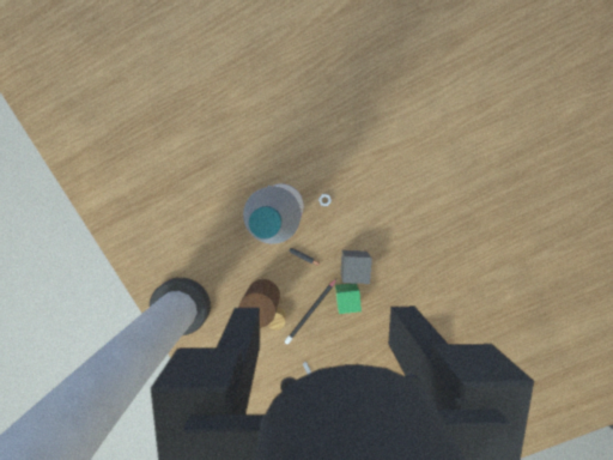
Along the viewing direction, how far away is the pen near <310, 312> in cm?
45.5

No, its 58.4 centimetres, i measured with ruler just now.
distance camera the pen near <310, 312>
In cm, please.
58.4

